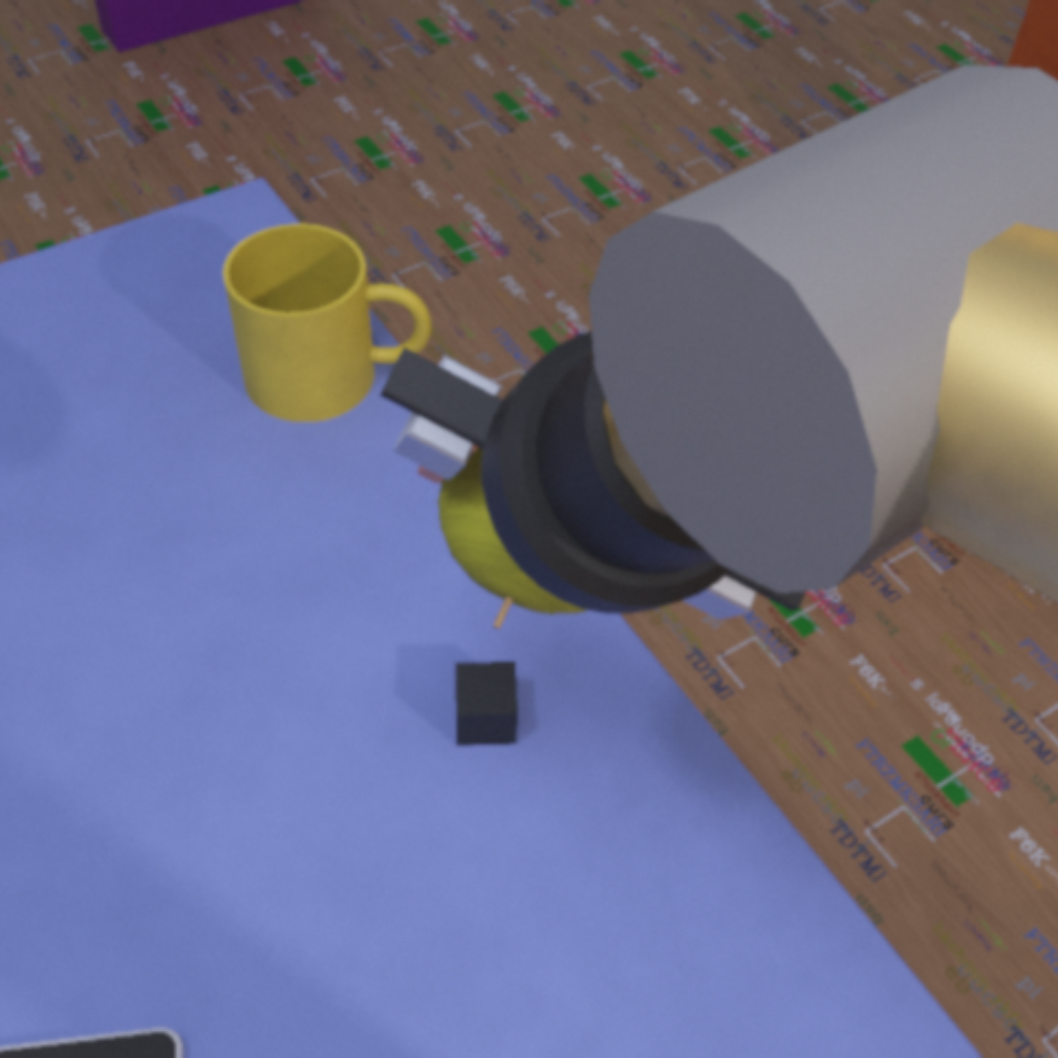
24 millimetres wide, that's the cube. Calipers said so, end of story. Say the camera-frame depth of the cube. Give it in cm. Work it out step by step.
Physical span ≈ 2.4 cm (from the question)
Edges: (457, 703), (516, 703)
Apparent span = 516 - 457 = 59 px
Focal length ≈ 1330 px
Depth = focal length * physical span / apparent span = 1330 * 2.4 / 59 = 54.1 cm
